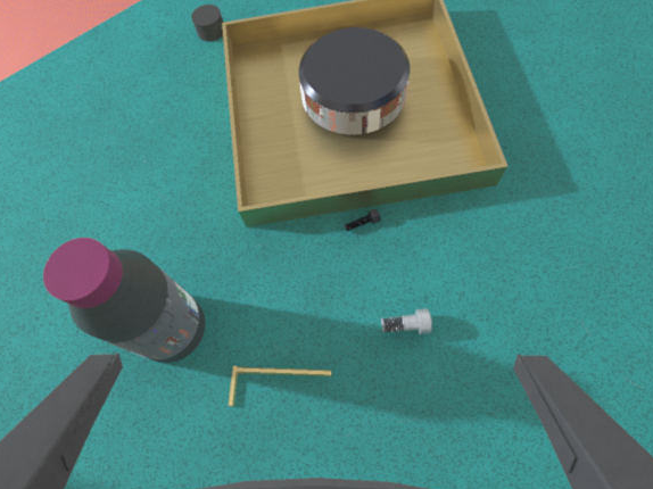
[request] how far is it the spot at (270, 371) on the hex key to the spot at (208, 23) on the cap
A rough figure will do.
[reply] Approx. 30 cm.
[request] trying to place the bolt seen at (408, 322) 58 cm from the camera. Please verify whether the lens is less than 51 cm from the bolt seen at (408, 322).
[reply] Yes.
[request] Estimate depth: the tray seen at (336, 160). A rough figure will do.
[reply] Approx. 35 cm.
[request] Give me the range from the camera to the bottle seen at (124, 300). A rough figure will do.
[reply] Approx. 21 cm.
